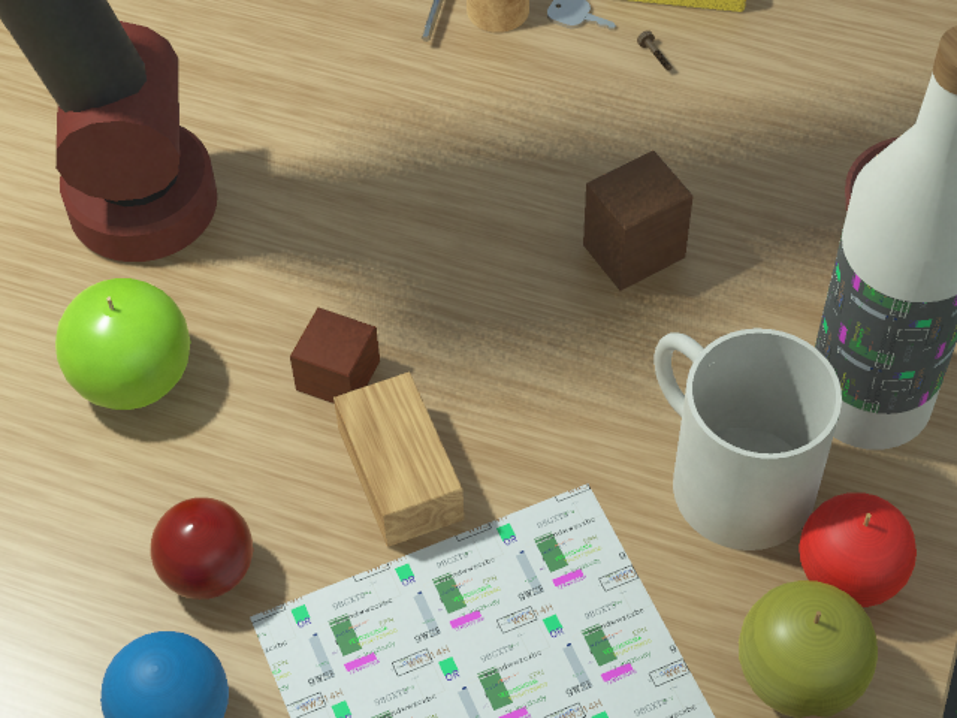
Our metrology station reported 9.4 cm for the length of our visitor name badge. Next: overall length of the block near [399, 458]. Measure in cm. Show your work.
Depth ≈ 106.1 cm
Edges: (369, 384), (430, 531)
Size in pixels = √((430 − 369)² + (531 − 384)²) = 159 px
Focal length ≈ 1840 px
Actual size = depth × size in pixels ÷ focal length = 106.1 × 159 ÷ 1840 = 9.2 cm
